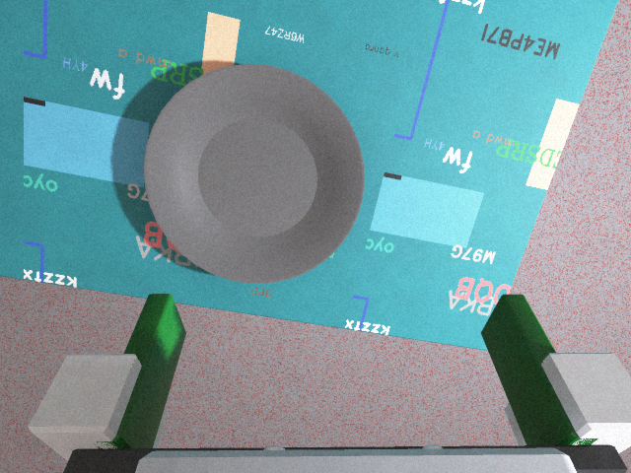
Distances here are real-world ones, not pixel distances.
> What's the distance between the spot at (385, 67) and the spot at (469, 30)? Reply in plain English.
~9 cm
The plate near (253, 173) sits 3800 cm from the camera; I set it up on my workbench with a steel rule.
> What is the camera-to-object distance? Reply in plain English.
About 38 cm, going by the photo. Is 3800 cm a typo?
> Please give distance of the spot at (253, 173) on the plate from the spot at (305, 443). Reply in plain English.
It's about 155 cm.
